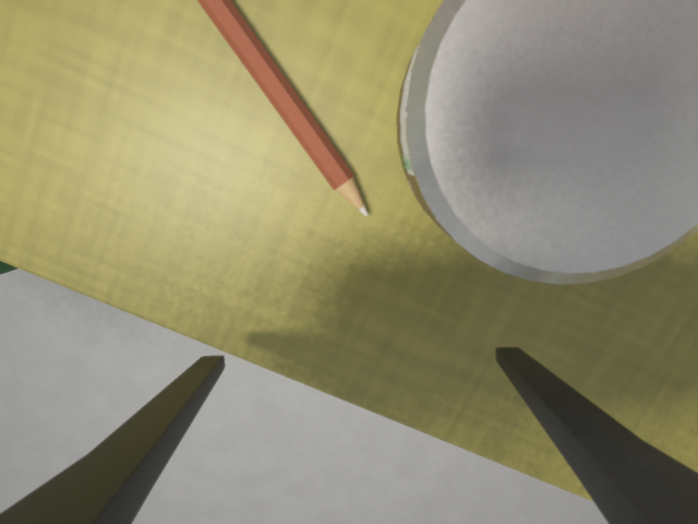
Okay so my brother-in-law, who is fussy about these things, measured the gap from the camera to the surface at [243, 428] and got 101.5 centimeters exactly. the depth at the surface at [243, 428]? 101.5 centimeters
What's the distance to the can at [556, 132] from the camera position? 10.7 centimeters
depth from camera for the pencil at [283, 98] 13.2 centimeters
